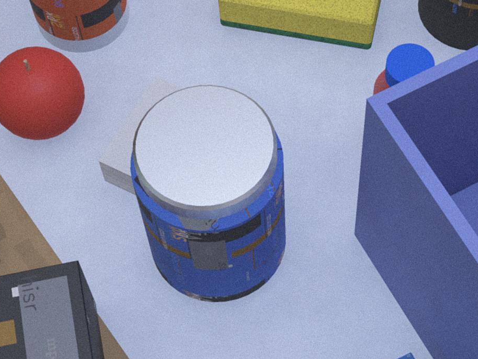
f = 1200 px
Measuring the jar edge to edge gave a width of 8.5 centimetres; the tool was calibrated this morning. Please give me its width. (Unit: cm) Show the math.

Real span ≈ 8.5 cm (as stated)
There's nothing to calculate: the width is 8.5 cm.
